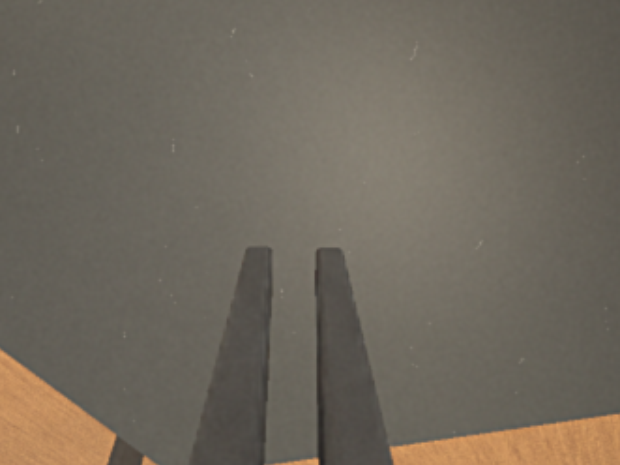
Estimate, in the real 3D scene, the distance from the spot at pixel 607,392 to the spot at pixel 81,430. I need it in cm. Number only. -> 254.1
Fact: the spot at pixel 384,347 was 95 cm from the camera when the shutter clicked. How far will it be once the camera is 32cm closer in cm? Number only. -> 63
